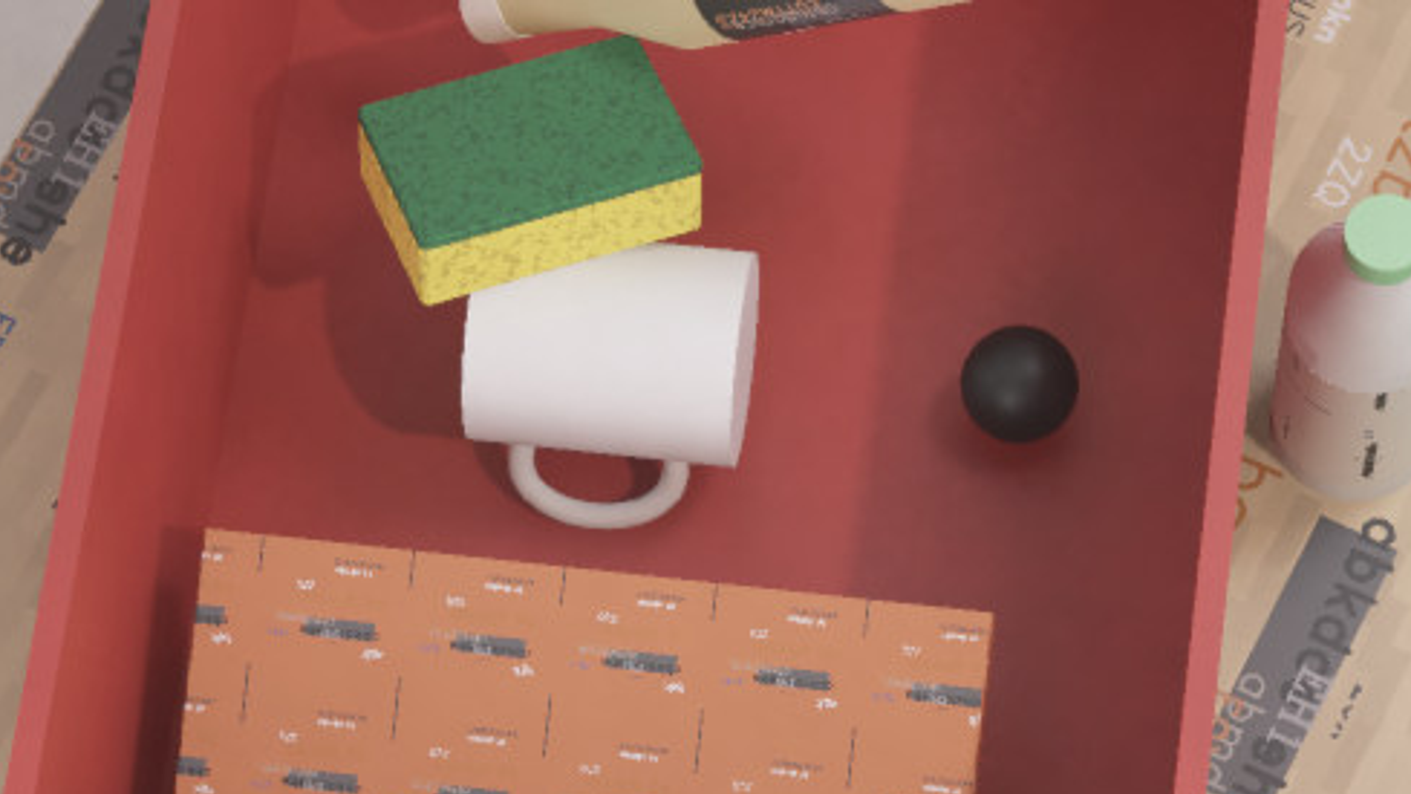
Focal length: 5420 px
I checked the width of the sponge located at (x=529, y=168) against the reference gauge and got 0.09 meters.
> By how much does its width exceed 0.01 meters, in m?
0.08
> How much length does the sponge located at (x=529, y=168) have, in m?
0.13
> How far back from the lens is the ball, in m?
2.34
